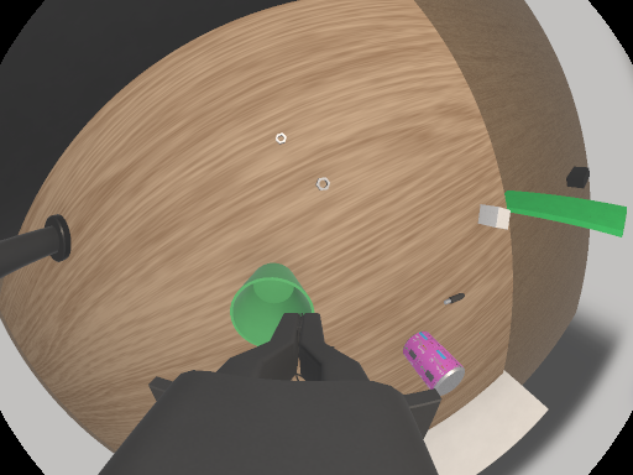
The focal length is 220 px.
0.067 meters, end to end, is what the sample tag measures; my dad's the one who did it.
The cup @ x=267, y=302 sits 0.31 meters from the camera.
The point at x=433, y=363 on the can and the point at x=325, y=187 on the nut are 0.32 meters apart.
